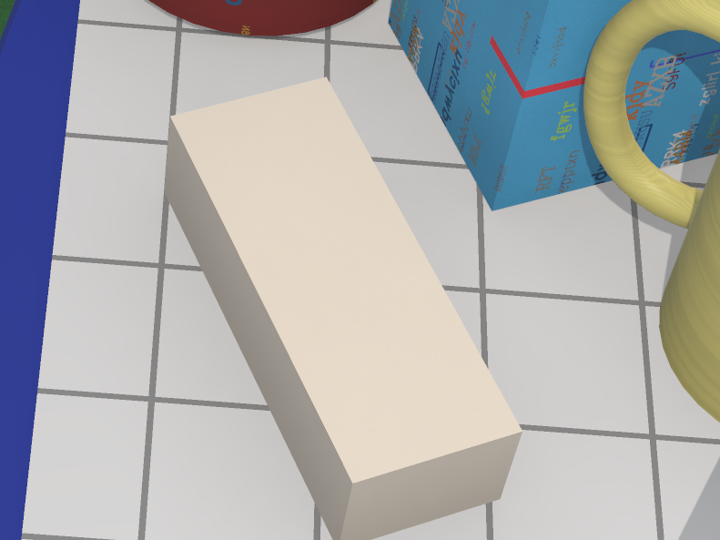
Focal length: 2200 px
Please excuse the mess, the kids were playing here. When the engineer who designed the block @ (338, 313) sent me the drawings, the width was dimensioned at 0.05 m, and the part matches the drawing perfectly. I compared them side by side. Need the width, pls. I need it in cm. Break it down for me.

Real span ≈ 5.0 cm (as stated)
There's nothing to calculate: the width is 5.0 cm.
